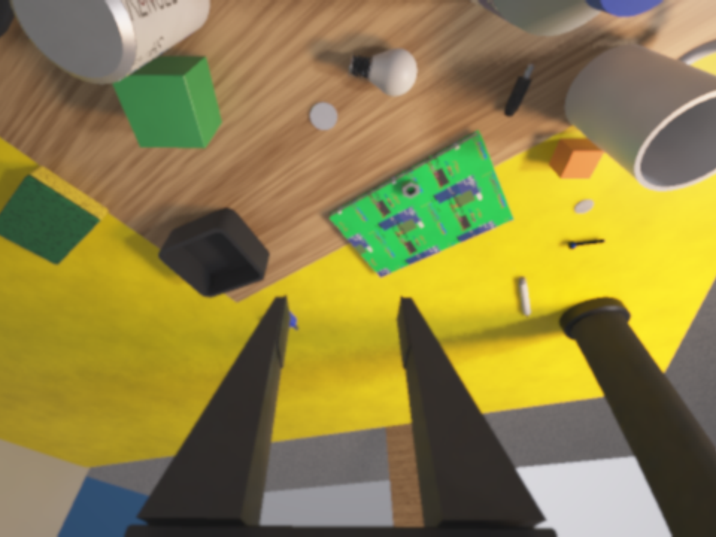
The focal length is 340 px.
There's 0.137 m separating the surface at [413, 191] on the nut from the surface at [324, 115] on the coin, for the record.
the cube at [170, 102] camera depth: 0.294 m
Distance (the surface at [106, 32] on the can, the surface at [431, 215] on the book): 0.363 m
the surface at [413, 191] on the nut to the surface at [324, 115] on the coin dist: 0.137 m
